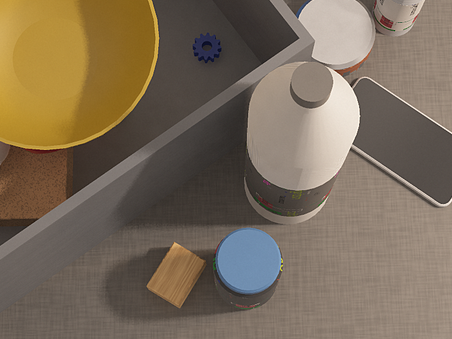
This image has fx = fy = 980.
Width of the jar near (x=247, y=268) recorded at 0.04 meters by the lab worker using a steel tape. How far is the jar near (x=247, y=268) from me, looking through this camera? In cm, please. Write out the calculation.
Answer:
Real size ≈ 4.0 cm, as given
Endpoints: (213, 257), (279, 279)
Apparent size = √((279 − 213)² + (279 − 257)²) = 70 px
Distance = focal length × real size ÷ apparent size = 980 × 4.0 ÷ 70 = 56.0 cm
